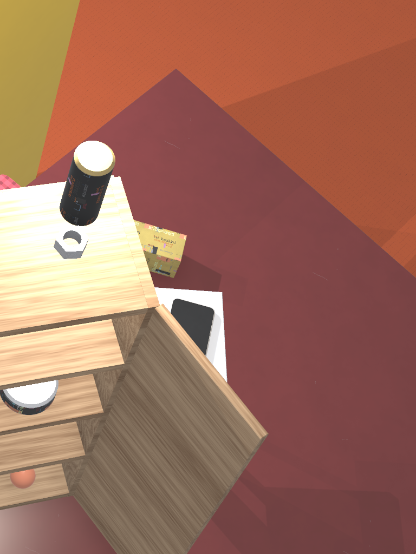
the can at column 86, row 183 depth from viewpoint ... 1.9 m
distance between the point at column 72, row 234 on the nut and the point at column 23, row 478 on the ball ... 0.67 m
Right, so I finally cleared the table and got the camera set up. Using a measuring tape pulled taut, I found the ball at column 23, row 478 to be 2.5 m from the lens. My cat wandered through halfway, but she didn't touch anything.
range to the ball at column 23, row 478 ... 2.5 m
